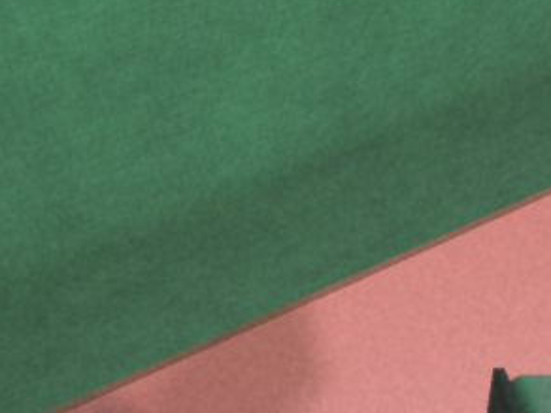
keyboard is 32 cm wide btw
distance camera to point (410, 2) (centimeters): 44.8
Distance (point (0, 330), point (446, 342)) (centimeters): 54.6
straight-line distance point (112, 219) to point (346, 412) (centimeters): 40.2
